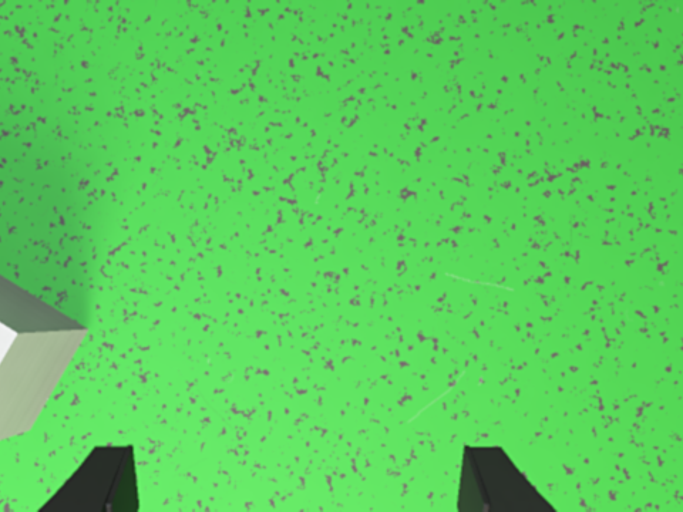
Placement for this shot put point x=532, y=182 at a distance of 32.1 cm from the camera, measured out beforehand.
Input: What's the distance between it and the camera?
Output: 32.1 cm
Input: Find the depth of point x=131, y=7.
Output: Approx. 33.8 cm
